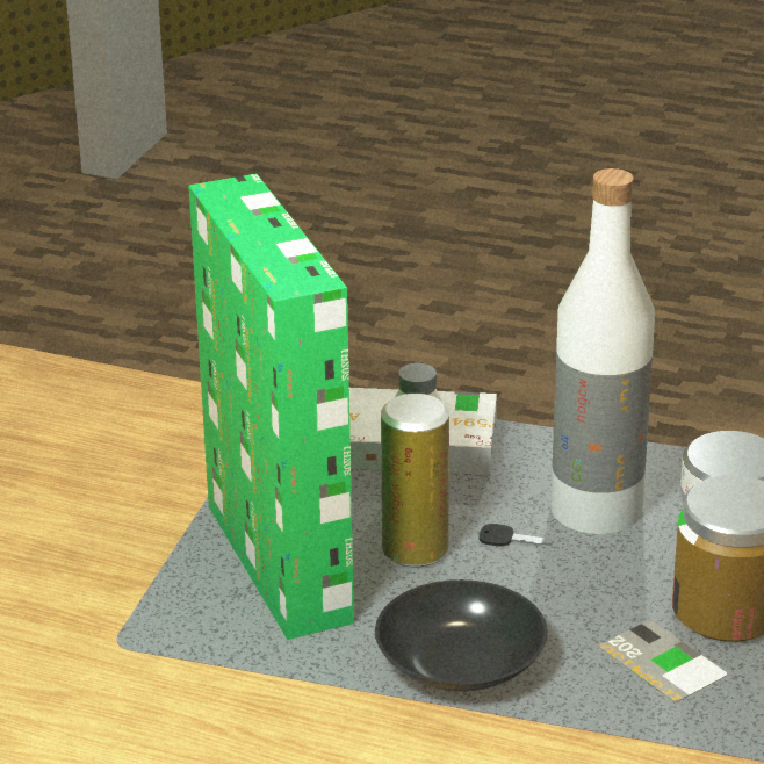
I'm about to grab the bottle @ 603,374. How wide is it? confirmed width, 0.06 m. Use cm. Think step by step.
Physical size ≈ 6.0 cm (your figure)
So the width is 6.0 cm.
